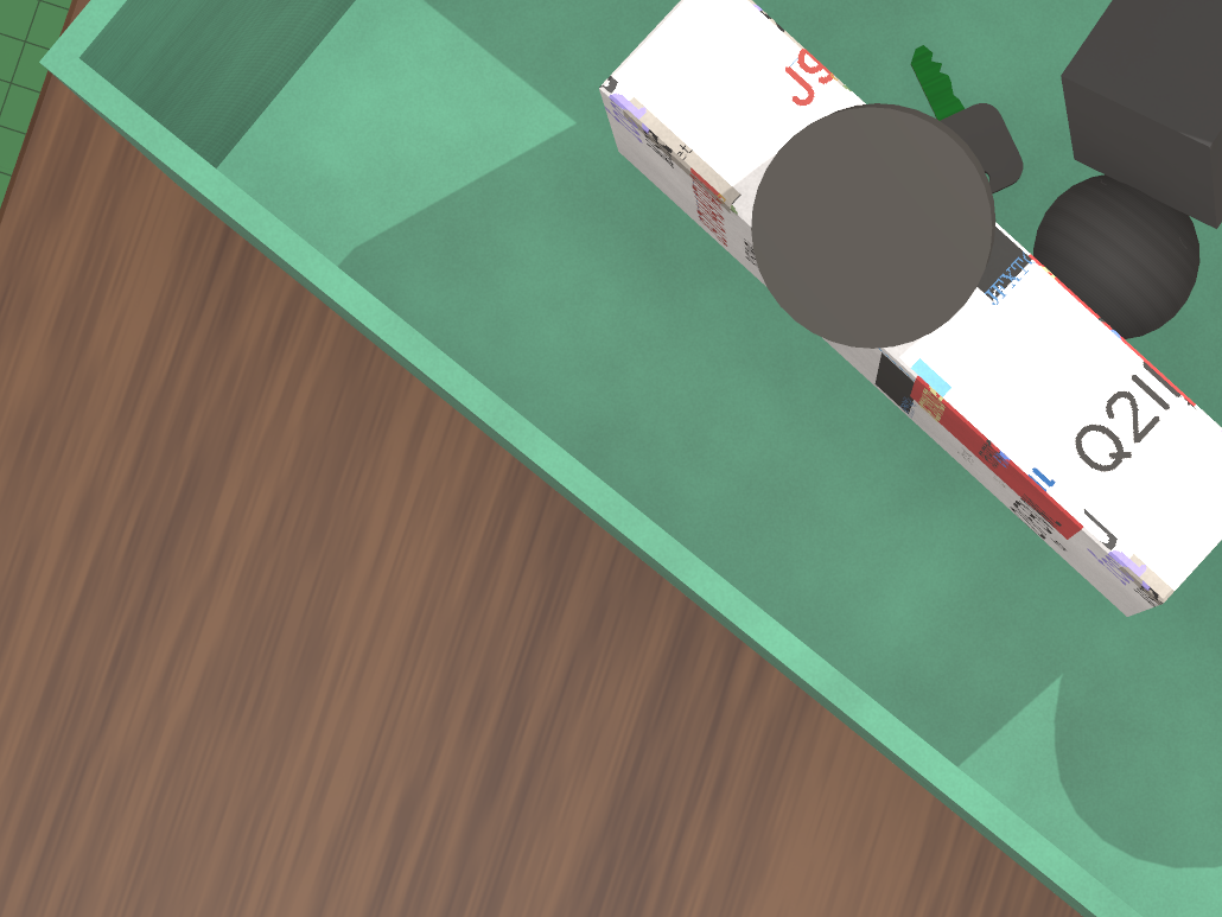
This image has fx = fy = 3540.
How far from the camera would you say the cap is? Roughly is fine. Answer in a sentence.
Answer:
I'd estimate 32 inches.
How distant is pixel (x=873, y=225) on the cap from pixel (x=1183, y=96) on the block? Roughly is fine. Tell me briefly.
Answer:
Around 4 inches, point to point.
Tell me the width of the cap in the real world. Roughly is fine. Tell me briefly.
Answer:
Maybe 2 inches.
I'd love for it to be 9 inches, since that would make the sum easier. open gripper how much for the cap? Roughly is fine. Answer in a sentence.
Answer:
I'd put it at 2 inches.
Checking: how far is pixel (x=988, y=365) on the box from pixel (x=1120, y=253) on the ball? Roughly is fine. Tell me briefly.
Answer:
Approximately 3 inches.
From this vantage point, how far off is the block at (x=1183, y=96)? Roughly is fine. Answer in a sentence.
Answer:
I'd say 34 inches.
